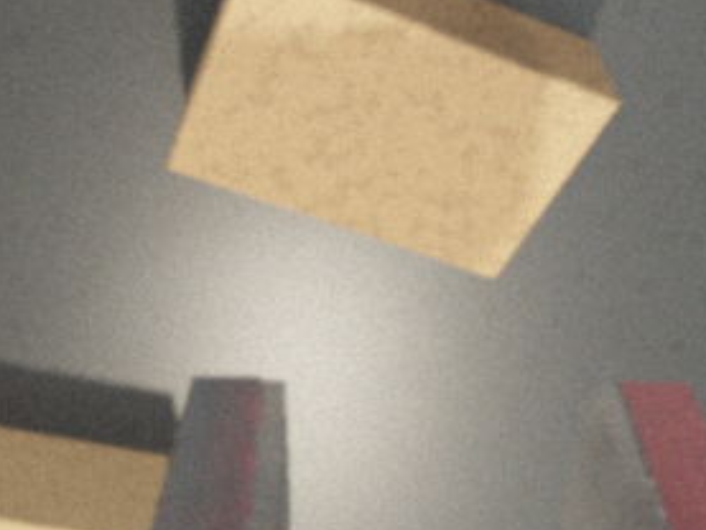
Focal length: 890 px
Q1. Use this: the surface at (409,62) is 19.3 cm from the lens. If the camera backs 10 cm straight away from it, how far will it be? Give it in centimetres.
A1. 29.3 cm

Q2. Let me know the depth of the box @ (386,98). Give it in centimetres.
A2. Approx. 19.9 cm

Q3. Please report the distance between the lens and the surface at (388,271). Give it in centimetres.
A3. Approx. 27.5 cm

